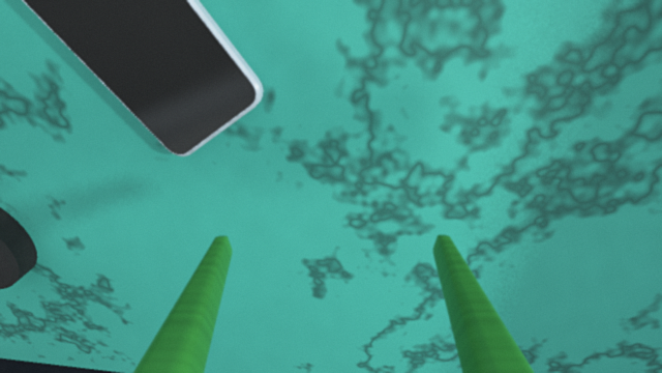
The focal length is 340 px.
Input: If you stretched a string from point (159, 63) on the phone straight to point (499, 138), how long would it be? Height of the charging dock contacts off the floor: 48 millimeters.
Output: about 184 millimeters
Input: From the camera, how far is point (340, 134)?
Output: about 193 millimeters
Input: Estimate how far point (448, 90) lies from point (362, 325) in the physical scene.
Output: about 198 millimeters
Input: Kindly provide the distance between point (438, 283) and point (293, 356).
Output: about 158 millimeters
